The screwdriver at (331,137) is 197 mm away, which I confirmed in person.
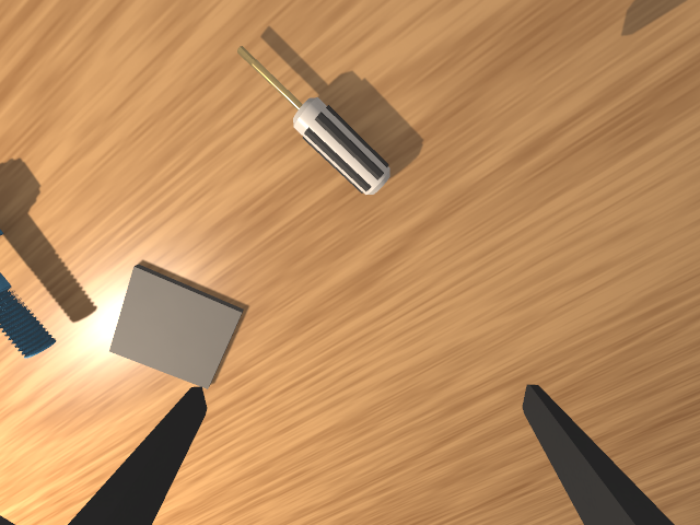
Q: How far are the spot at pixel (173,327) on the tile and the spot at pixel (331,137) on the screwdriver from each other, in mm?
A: It comes to 195 mm.
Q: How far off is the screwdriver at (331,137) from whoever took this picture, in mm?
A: It's 197 mm away.
